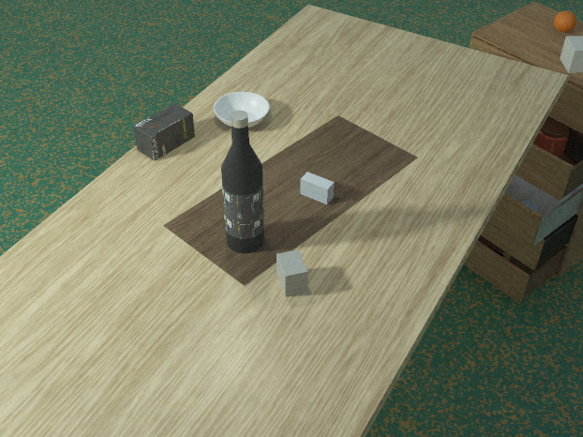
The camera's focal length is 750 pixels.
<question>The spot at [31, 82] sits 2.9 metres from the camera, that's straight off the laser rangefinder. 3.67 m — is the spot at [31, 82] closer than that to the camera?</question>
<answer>Yes</answer>
